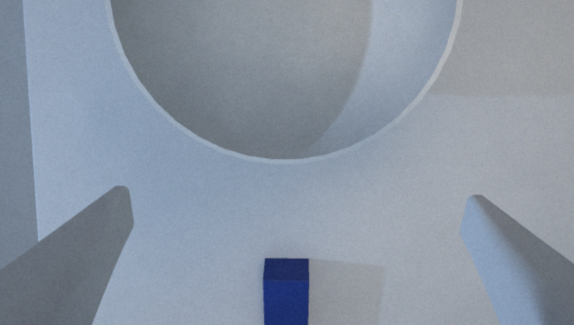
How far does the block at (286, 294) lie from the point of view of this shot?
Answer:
40 centimeters
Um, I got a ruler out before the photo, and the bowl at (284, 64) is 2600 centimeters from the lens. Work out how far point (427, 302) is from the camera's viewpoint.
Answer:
43.6 centimeters
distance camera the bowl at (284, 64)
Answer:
2600 centimeters can't be right. It looks like about 33.2 centimeters.
